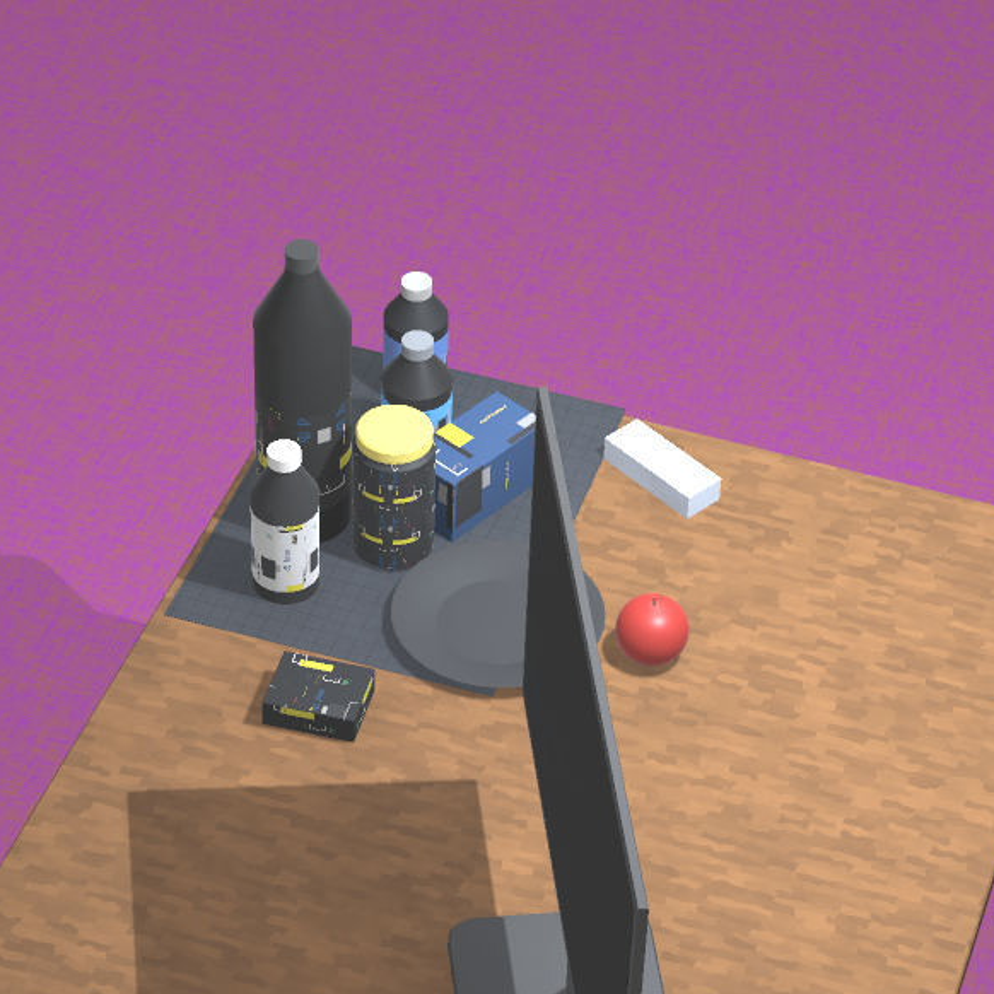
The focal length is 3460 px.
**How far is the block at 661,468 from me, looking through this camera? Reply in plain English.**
Looks like 3.28 m.

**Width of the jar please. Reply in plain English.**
That'd be about 0.07 m.

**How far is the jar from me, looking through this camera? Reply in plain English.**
I'd say 3.12 m.

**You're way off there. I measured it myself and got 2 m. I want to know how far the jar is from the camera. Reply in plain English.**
The stated value is 2 m.

